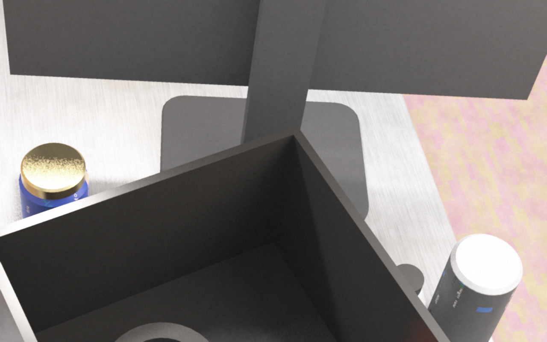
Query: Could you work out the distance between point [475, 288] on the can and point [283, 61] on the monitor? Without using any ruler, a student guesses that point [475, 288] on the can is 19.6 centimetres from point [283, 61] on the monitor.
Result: About 27.2 centimetres.
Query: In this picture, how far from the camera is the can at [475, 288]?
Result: About 97.3 centimetres.
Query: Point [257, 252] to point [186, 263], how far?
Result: About 8.1 centimetres.
